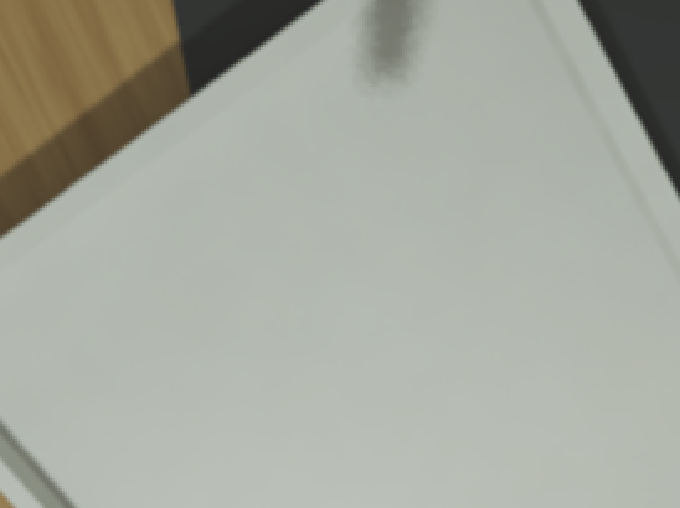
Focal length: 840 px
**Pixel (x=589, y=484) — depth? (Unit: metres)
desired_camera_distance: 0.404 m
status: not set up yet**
0.211

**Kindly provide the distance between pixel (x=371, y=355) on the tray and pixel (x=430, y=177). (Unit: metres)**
0.042

